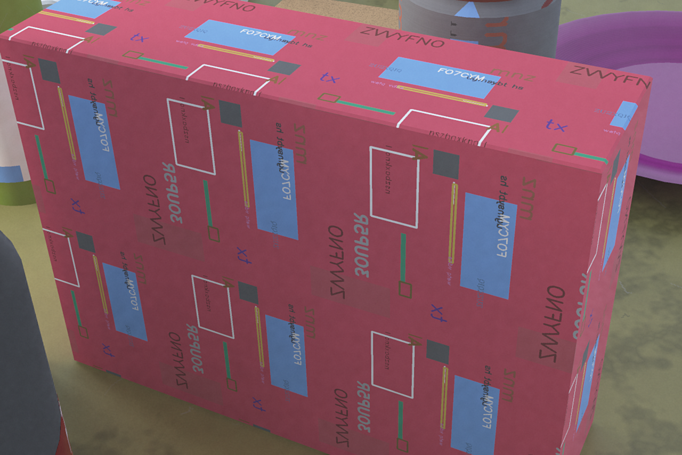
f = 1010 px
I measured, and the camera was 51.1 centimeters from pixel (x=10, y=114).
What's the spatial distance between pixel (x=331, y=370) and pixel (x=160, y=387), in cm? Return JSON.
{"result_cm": 9.3}

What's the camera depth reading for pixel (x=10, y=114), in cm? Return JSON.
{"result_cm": 51.1}

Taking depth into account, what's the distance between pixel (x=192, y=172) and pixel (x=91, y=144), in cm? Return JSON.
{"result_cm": 4.3}

